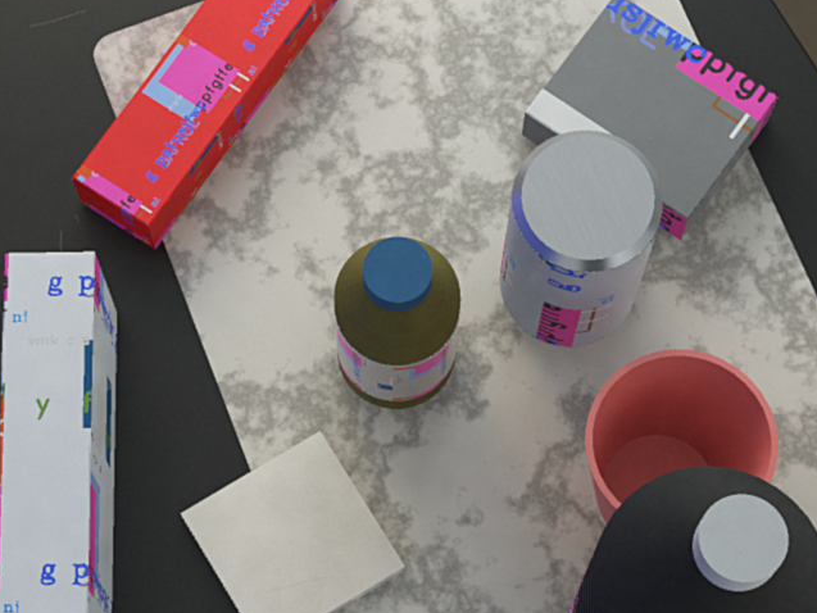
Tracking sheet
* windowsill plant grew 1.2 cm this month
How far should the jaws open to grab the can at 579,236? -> About 6 cm.
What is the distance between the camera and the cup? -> About 110 cm.
